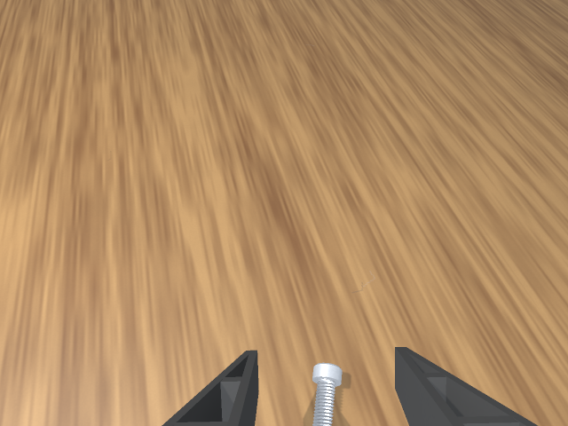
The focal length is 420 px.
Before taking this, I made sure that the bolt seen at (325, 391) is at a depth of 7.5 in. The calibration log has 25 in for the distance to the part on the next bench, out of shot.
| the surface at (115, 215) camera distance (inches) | 10.3 |
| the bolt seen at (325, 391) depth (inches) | 7.5 |
